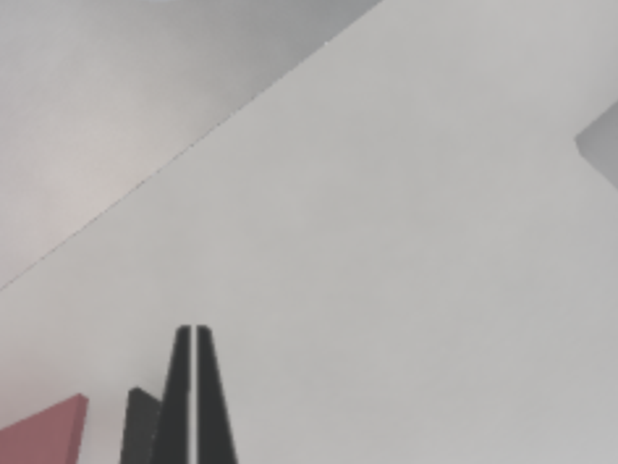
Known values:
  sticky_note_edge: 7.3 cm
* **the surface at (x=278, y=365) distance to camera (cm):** 178.1
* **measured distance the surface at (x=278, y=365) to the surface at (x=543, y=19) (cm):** 132.1
